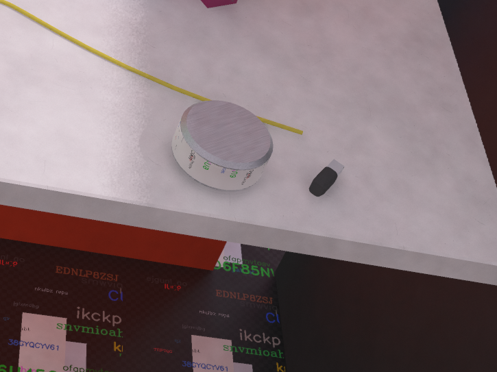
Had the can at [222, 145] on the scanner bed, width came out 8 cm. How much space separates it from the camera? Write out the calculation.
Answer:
Actual size = 8.0 cm (your figure)
Endpoints: (178, 126), (266, 164)
Apparent size = √((266 − 178)² + (164 − 126)²) = 96 px
Focal length ≈ 1200 px
Depth = focal length × actual size / apparent size = 1200 × 8.0 / 96 = 100.0 cm
